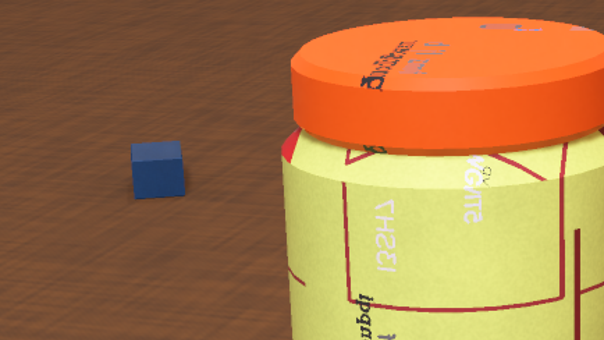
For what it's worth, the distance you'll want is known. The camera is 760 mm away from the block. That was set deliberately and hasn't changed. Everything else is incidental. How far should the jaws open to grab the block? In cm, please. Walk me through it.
Depth ~ 76.0 cm (as stated)
Opposite edges: (133, 172), (183, 167)
Span in the image = sqrt((183 - 133)**2 + (172 - 167)**2) = 50 px
Focal length ~ 1800 px
Actual span = depth * span in the image / focal length = 76.0 * 50 / 1800 = 2.1 cm
